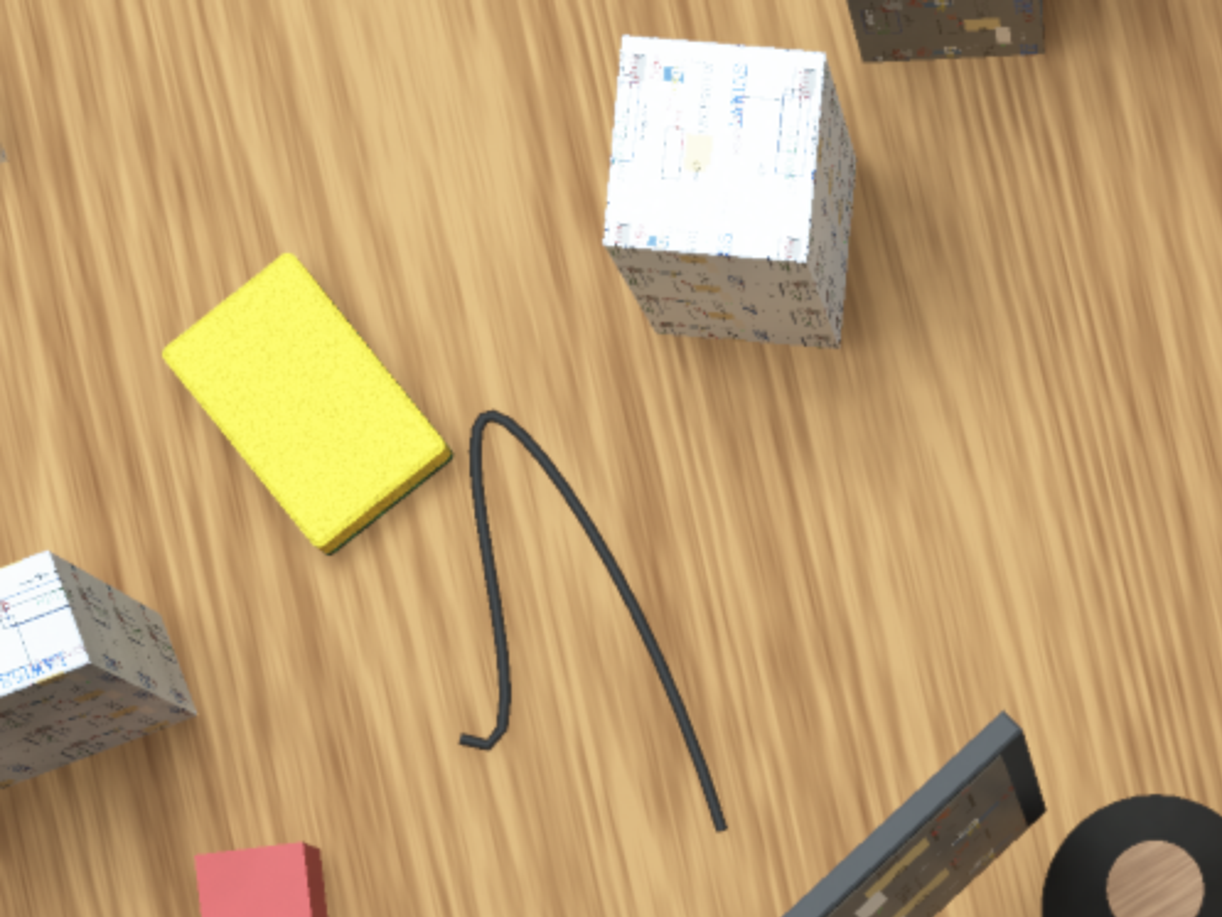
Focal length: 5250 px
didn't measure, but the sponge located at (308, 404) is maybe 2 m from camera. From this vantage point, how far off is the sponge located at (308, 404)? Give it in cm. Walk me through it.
True size ≈ 9.7 cm
Endpoints: (224, 300), (390, 507)
Apparent size = √((390 - 224)² + (507 - 300)²) = 265 px
Distance = focal length × true size / apparent size = 5250 × 9.7 / 265 = 192.2 cm
